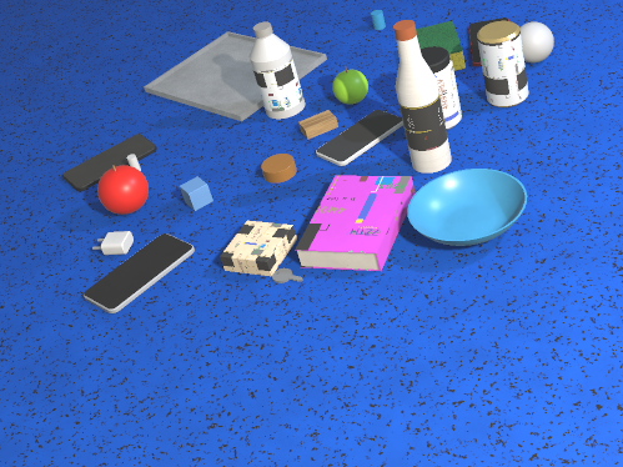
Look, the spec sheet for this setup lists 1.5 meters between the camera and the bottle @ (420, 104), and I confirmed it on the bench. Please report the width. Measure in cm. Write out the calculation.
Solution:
Depth ≈ 150.0 cm (from the question)
Endpoints: (399, 100), (438, 92)
Apparent size = √((438 − 399)² + (100 − 92)²) = 40 px
Focal length ≈ 1080 px
Actual size = depth × apparent size / focal length = 150.0 × 40 / 1080 = 5.6 cm
